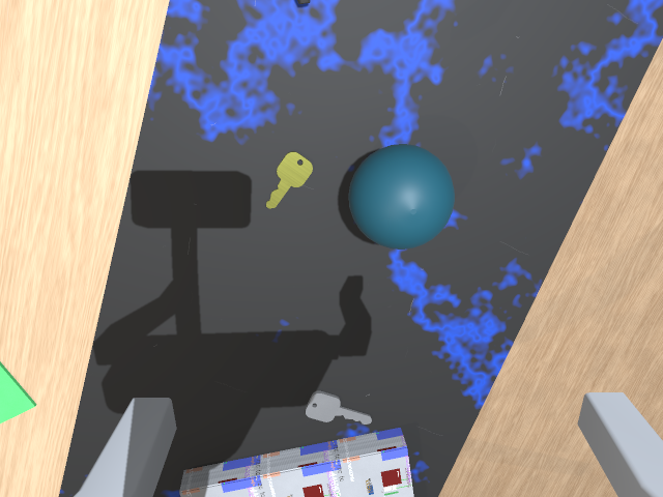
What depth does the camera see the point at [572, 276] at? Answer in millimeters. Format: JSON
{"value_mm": 1121}

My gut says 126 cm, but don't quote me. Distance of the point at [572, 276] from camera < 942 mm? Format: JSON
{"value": false}

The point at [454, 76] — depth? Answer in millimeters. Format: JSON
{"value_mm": 361}

